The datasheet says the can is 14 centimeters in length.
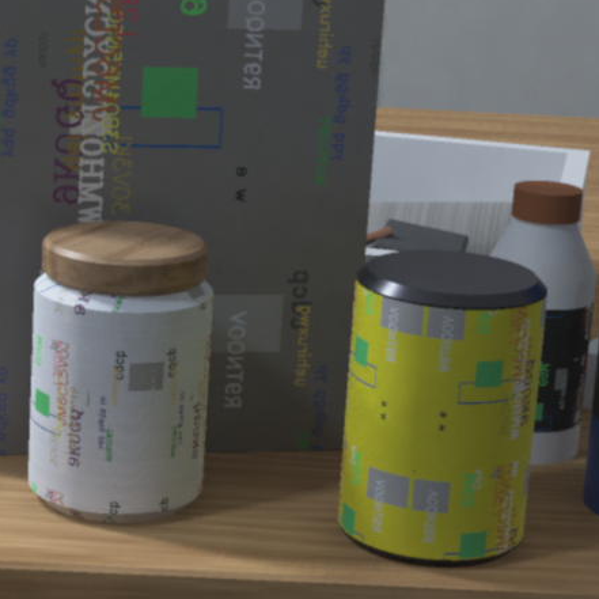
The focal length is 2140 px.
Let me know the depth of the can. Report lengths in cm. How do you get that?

Real size = 14.0 cm (your figure)
Edge pixels: (423, 566), (455, 251)
Apparent size = sqrt((455 - 423)**2 + (566 - 251)**2) = 317 px
Depth = focal length * real size / apparent size = 2140 * 14.0 / 317 = 94.5 cm
